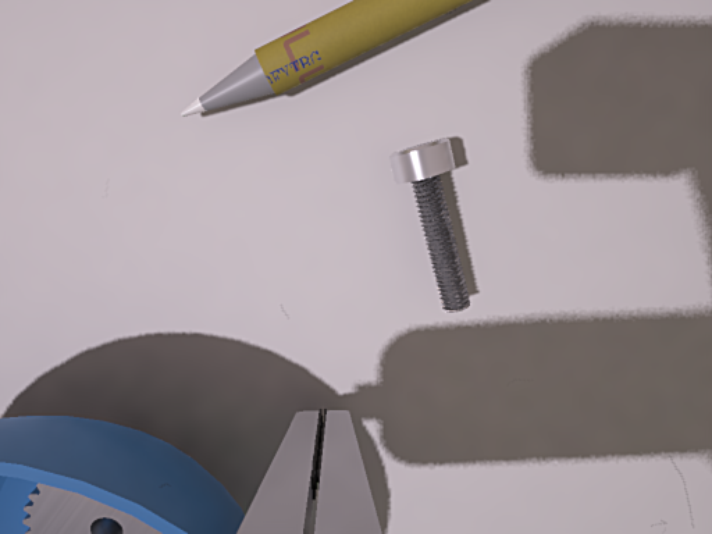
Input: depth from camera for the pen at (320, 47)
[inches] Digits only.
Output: 3.6
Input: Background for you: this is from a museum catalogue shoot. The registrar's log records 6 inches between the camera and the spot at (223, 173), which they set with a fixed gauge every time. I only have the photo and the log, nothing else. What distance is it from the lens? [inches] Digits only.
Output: 6
